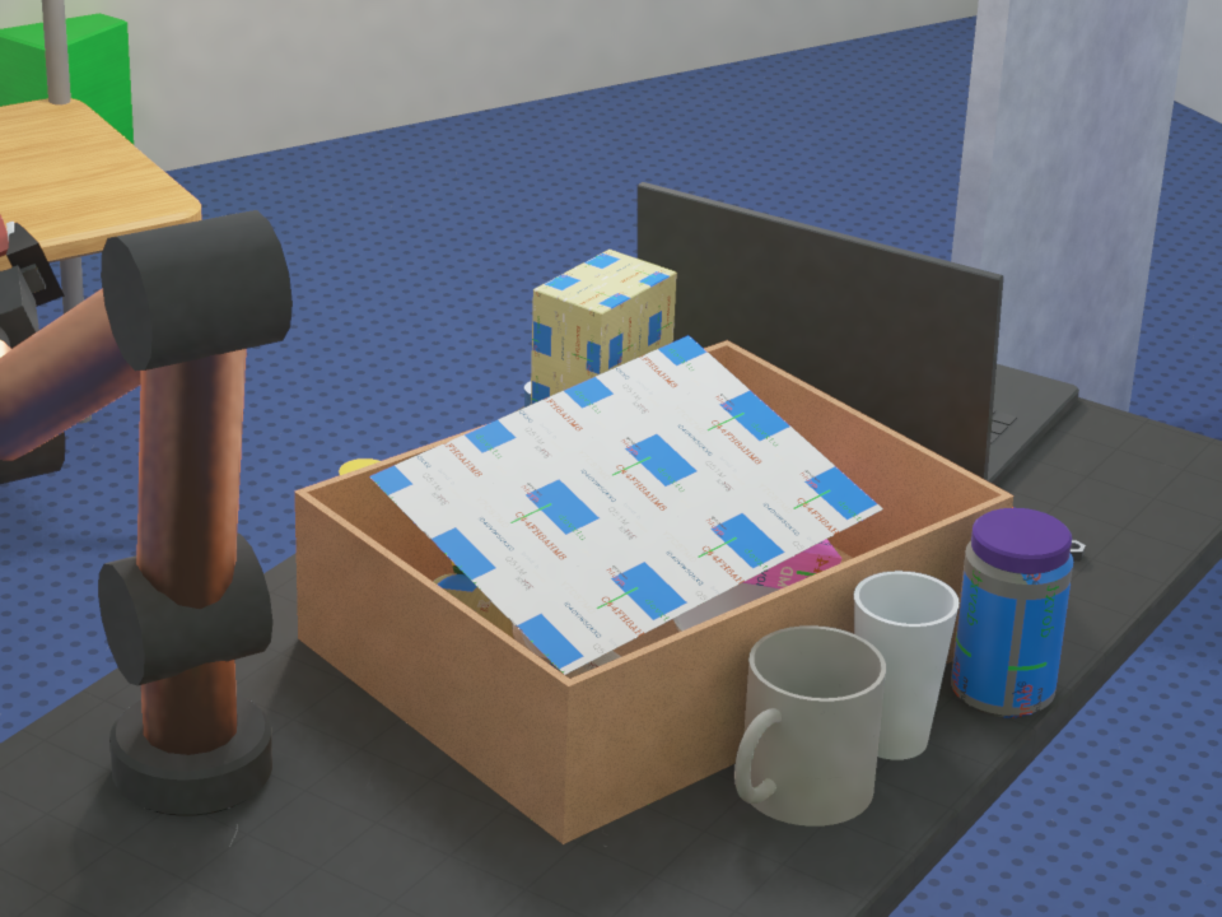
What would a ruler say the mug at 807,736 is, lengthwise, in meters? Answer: Approximately 0.13 m.
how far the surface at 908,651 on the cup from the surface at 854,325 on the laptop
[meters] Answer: Approximately 0.41 m.
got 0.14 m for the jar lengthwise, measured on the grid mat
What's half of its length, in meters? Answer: 0.07 m.
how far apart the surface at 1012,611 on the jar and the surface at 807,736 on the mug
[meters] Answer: Approximately 0.19 m.
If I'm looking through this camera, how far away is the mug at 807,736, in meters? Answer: Approximately 1.66 m.
